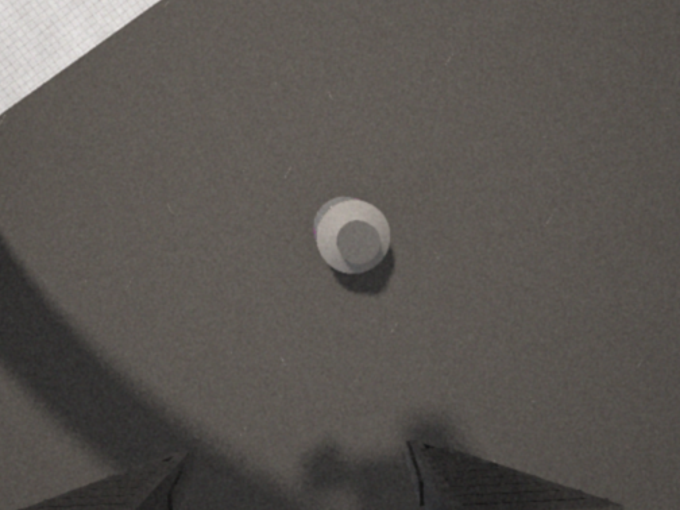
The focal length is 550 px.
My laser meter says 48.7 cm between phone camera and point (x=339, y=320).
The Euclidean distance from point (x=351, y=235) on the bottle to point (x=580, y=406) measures 30.7 cm.
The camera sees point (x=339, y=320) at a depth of 48.7 cm.
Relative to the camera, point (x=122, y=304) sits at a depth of 47 cm.
